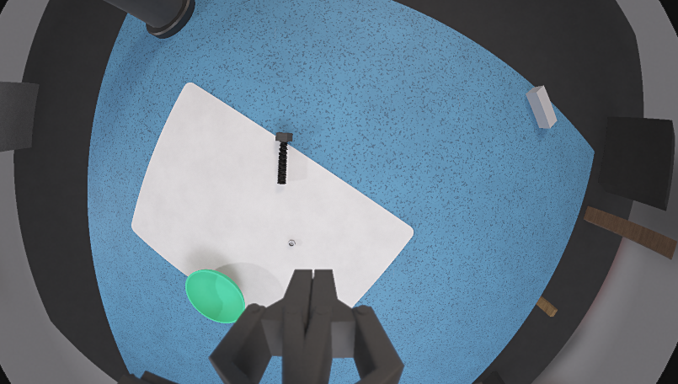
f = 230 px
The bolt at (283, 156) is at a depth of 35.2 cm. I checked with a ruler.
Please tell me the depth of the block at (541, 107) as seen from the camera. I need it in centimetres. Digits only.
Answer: 34.1
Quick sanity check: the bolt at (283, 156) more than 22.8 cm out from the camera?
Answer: Yes.
